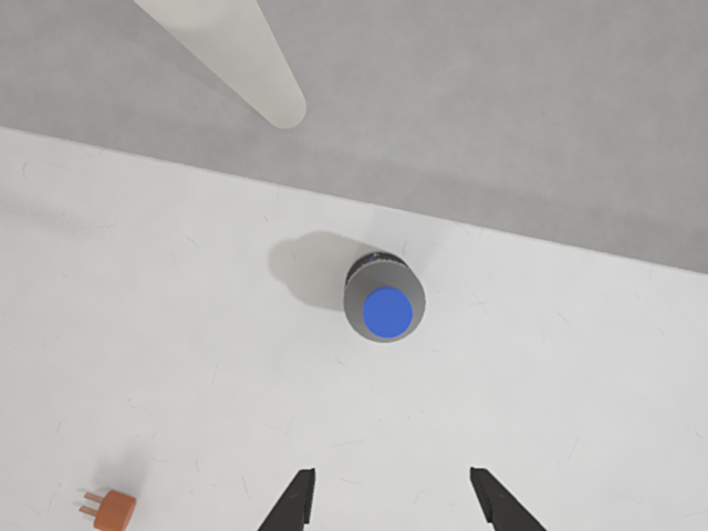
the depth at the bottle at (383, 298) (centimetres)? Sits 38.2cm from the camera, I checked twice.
38.2cm
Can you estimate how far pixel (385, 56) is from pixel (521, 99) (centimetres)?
34.6cm
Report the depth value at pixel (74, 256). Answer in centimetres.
51.2cm
